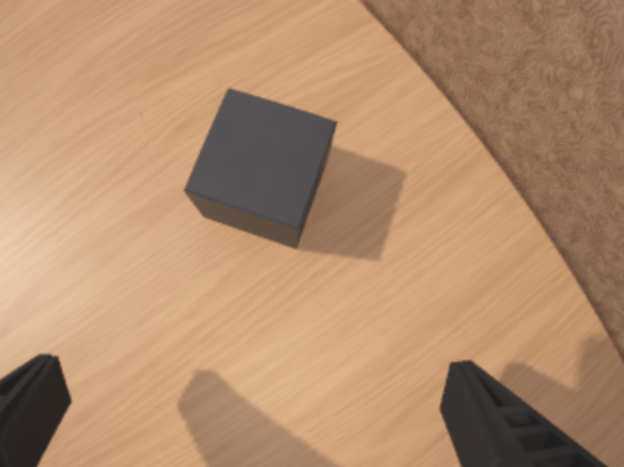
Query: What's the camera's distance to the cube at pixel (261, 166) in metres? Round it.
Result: 0.13
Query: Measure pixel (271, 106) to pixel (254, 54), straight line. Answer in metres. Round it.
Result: 0.05
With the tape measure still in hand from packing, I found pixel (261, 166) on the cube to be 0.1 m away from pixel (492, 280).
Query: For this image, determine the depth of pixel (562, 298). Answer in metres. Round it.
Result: 0.17
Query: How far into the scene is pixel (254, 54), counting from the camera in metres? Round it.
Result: 0.19
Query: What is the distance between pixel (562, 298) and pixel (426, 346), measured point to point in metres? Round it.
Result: 0.06
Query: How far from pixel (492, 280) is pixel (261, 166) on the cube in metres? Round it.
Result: 0.1
